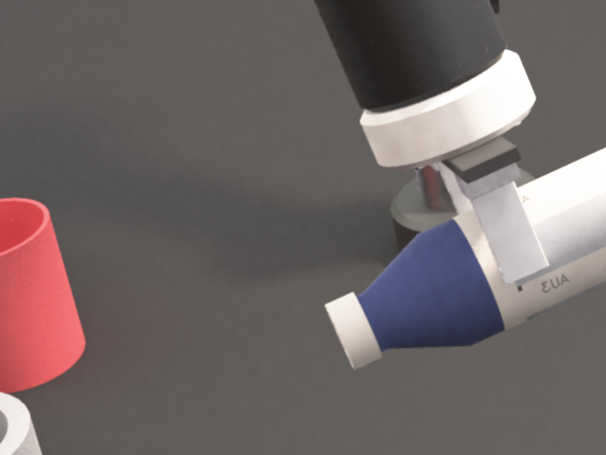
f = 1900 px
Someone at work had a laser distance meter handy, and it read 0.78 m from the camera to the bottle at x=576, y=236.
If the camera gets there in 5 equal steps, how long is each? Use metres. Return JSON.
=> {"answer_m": 0.156}
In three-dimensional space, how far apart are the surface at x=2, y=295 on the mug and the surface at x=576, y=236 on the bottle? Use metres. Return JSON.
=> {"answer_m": 0.473}
